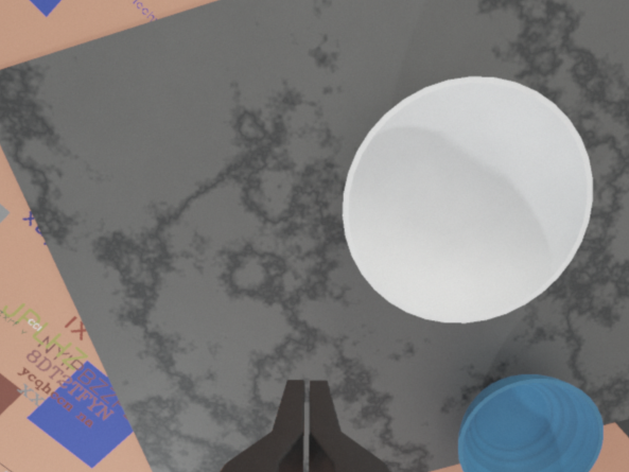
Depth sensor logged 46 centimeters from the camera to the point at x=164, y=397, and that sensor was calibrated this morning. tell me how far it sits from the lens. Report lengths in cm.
46 centimeters
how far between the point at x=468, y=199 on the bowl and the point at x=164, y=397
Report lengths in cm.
32.6 centimeters
